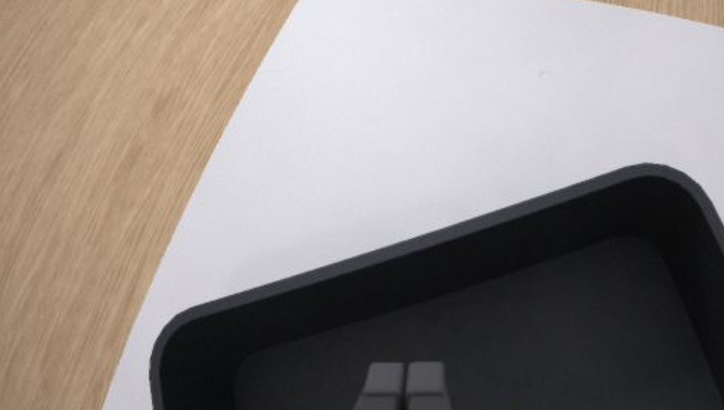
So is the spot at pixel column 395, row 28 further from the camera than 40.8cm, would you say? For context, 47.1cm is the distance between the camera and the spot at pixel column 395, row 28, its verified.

Yes

